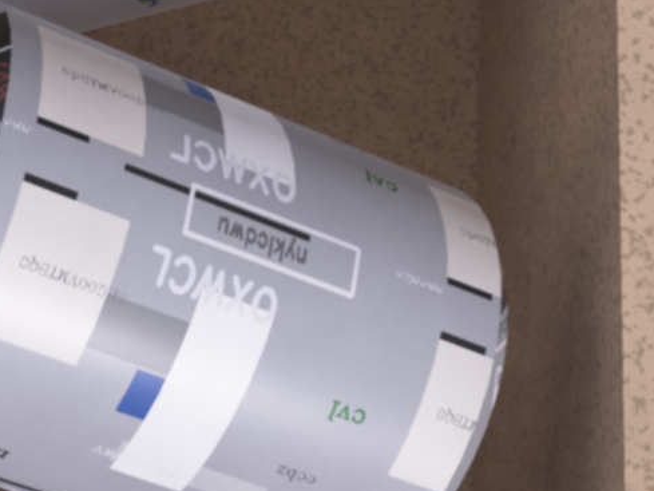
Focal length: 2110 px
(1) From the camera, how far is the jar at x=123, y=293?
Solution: Somewhere near 37.9 cm.
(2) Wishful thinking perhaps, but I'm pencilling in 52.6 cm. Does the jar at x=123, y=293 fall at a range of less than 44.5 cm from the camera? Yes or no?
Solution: Yes.
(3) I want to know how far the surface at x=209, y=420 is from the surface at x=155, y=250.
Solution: About 3.4 cm, straight-line.
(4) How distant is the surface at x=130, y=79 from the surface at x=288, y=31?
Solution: I'd say 28.1 cm.
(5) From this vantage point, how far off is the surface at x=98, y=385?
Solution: Its depth is about 38.3 cm.
